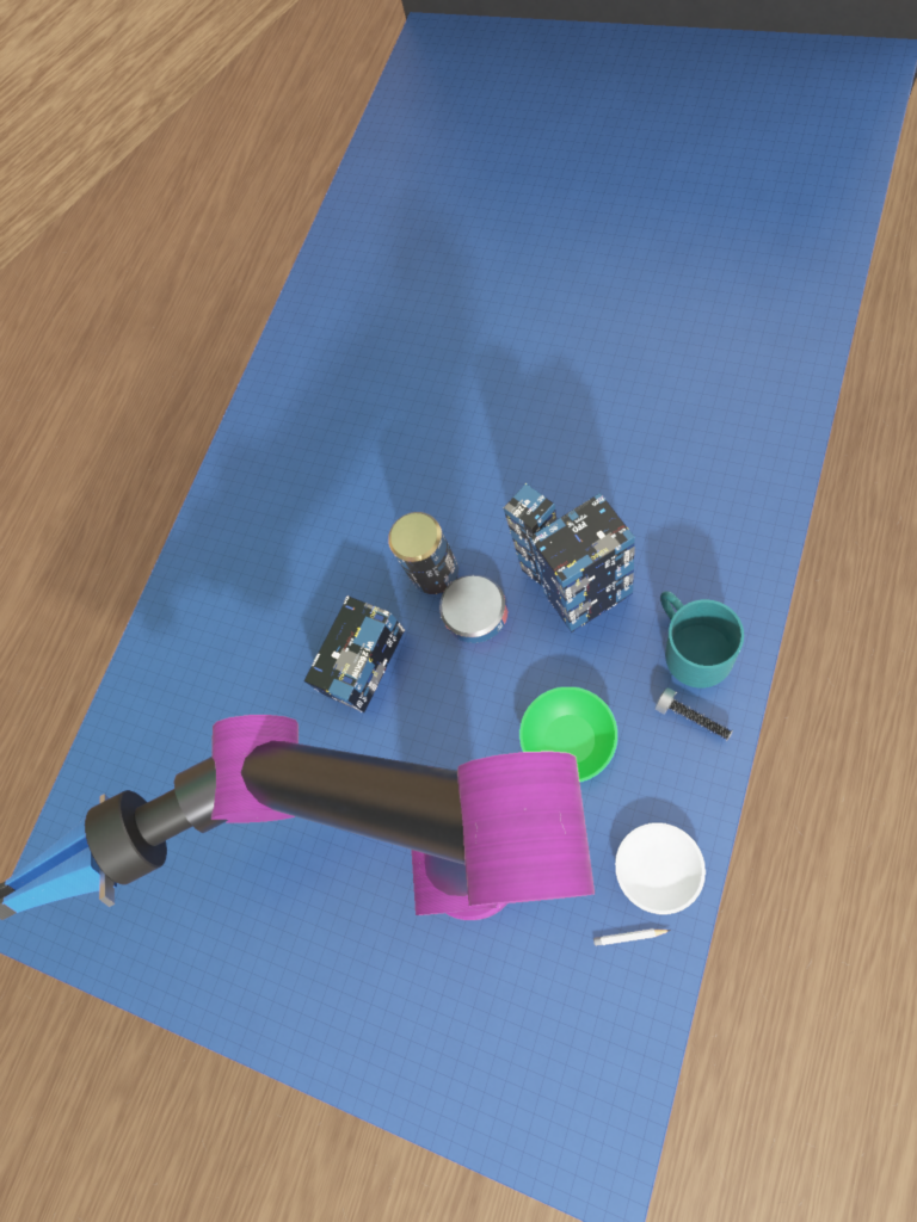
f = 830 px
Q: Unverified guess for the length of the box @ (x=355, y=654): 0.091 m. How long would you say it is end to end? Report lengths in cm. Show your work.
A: Distance ≈ 101.8 cm
Endpoints: (333, 698), (378, 608)
Span in pixels = √((378 - 333)² + (698 - 608)²) = 101 px
True span = distance × span in pixels / focal length = 101.8 × 101 / 830 = 12.4 cm
